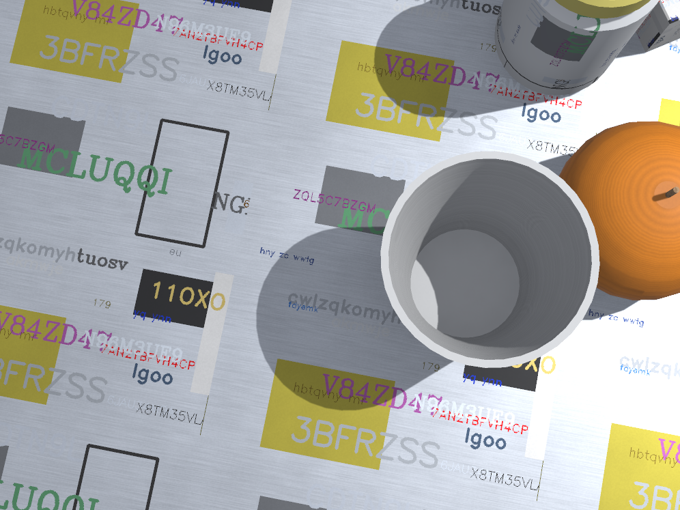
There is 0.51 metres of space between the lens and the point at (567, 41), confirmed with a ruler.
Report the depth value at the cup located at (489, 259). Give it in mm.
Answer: Around 589 mm.
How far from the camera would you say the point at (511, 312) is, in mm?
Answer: Around 584 mm.
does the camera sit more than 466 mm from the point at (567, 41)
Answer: Yes.
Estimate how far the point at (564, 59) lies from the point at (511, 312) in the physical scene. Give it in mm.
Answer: Around 159 mm.
